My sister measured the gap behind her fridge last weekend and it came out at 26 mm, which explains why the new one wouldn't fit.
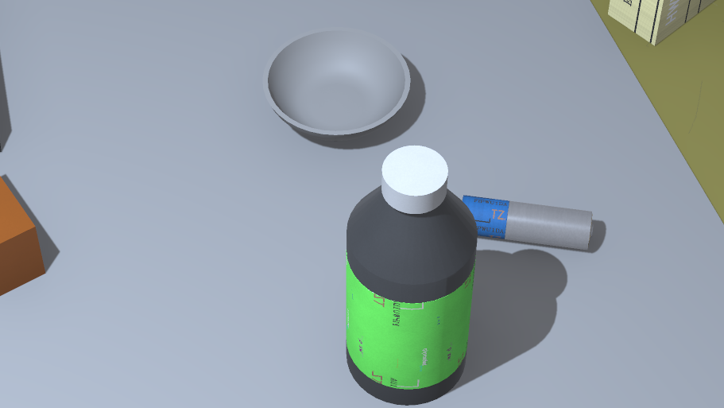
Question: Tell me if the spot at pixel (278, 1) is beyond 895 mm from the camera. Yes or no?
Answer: yes

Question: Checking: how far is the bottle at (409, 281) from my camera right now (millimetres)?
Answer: That's 802 mm.

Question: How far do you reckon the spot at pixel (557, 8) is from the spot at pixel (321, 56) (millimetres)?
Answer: About 153 mm apart.

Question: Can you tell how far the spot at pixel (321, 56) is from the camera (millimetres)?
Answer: Around 1020 mm.

